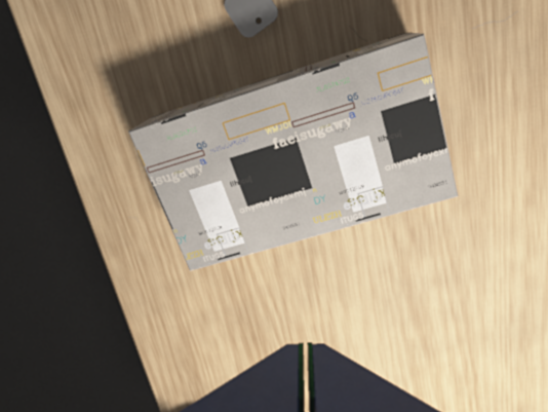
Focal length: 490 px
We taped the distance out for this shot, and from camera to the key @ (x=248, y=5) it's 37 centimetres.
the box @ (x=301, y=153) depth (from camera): 34.9 centimetres
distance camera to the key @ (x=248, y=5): 37 centimetres
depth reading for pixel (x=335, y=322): 46.5 centimetres
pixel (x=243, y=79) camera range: 39.3 centimetres
